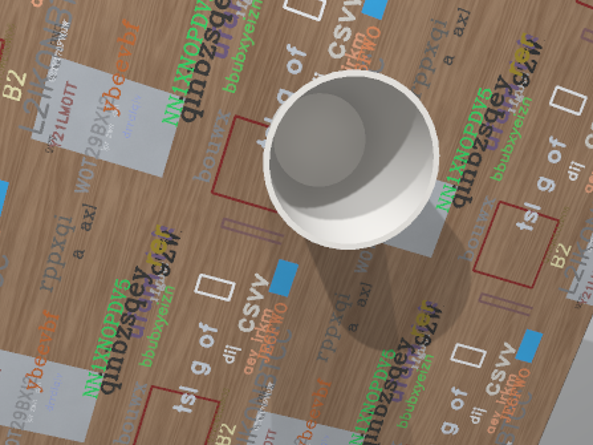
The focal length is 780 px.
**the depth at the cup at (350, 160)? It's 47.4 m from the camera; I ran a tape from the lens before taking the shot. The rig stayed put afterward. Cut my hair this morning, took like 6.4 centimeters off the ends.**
47.4 m can't be right. It looks like about 47.4 centimeters.

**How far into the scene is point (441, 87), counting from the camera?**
47.7 centimeters

